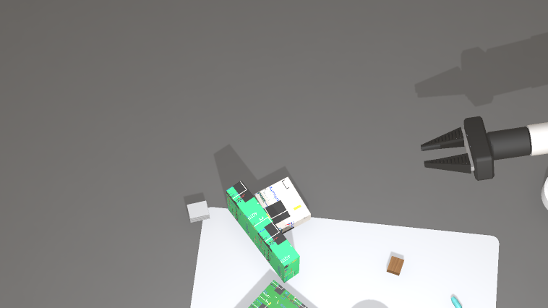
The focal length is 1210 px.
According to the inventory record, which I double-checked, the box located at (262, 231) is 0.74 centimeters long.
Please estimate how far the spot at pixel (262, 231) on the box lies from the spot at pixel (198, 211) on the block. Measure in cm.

~15 centimeters

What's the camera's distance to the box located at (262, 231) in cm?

~215 centimeters

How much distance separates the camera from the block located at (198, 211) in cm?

~224 centimeters

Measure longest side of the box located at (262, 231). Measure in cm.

That 0.74 centimeters doesn't fit this picture. I'd estimate 19 centimeters.

